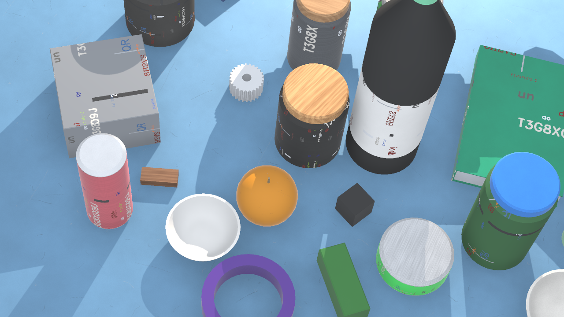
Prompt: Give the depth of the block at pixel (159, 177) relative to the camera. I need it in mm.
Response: 1290 millimetres.

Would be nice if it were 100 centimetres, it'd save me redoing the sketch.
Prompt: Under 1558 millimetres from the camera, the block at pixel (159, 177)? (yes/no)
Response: Yes.

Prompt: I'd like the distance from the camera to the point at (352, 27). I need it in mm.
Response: 1427 millimetres.

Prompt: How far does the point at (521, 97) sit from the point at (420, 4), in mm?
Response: 329 millimetres.

